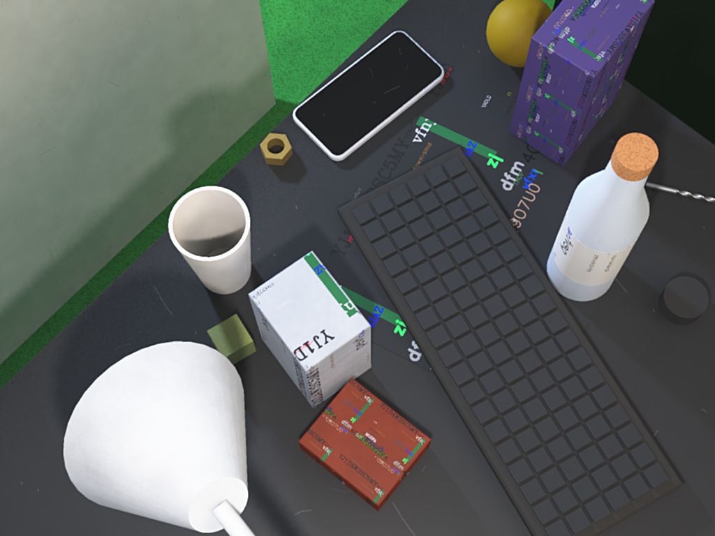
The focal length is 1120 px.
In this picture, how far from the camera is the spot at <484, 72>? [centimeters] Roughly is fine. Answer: 108 centimeters
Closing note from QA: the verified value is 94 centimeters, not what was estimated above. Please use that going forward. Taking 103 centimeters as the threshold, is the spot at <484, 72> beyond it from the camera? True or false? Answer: False
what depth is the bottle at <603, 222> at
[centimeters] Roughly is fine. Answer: 74 centimeters
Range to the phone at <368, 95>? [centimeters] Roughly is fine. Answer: 93 centimeters
